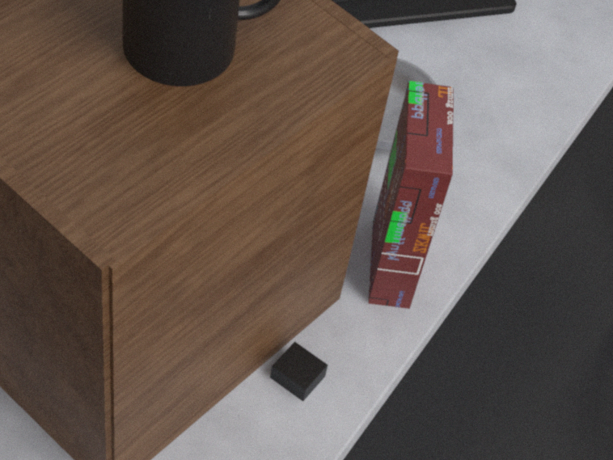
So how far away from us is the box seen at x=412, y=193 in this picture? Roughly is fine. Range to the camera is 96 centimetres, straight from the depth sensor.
96 centimetres
